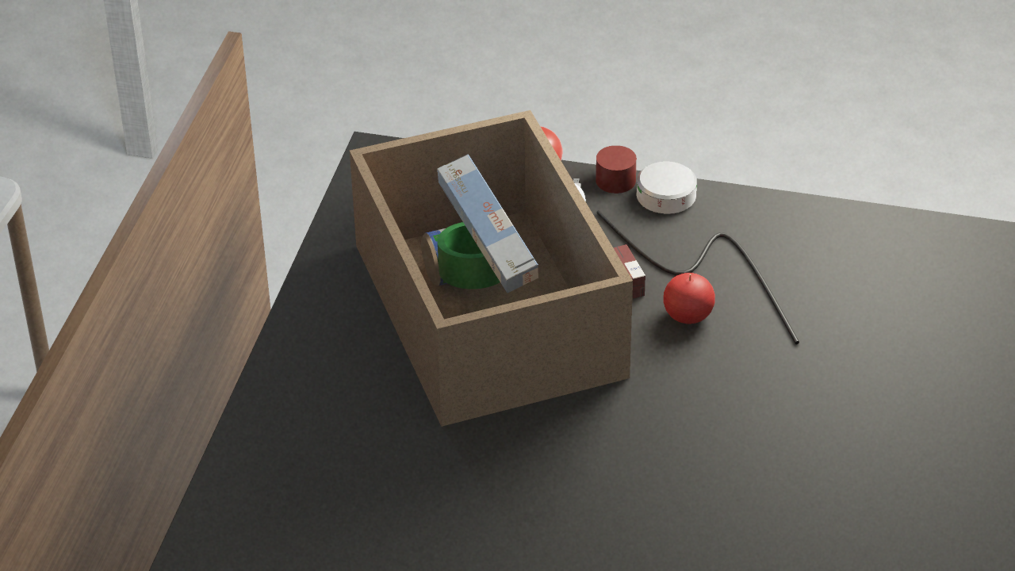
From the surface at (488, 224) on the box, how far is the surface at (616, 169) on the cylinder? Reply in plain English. Roughly 0.35 metres in a straight line.
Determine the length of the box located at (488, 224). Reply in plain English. Probably 0.2 metres.
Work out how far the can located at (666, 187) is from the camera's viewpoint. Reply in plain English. That's 3.3 metres.
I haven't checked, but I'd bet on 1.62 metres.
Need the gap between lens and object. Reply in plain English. About 3.3 metres.
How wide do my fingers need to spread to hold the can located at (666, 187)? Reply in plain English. Just about 0.08 metres.
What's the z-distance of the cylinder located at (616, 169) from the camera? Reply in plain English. 3.32 metres or so.
